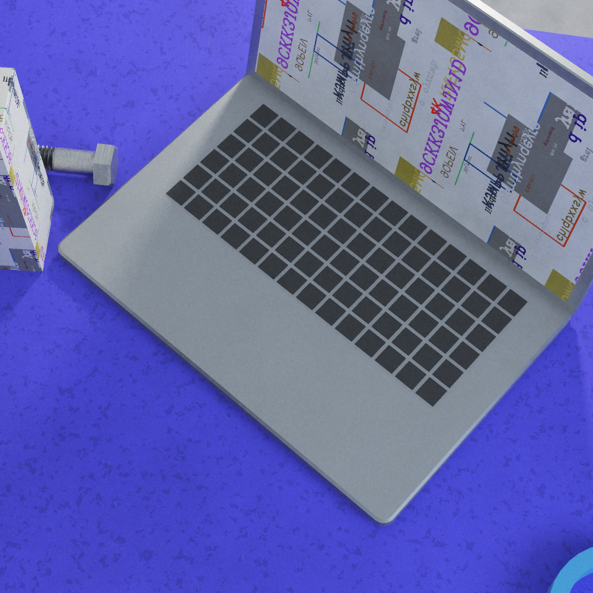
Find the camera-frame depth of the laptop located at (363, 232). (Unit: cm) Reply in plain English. In camera coordinates, the laptop located at (363, 232) has a depth of 100.3 cm.
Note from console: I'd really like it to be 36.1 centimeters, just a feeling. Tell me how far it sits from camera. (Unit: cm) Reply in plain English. The depth at the laptop located at (363, 232) is 100.3 cm.
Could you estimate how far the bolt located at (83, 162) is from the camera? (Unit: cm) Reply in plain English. In camera coordinates, the bolt located at (83, 162) has a depth of 101.4 cm.
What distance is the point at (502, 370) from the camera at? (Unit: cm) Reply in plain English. Relative to the camera, the point at (502, 370) sits at a depth of 95.3 cm.
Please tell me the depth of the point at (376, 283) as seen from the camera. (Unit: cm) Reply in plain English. The distance between the lens and the point at (376, 283) is 98.4 cm.
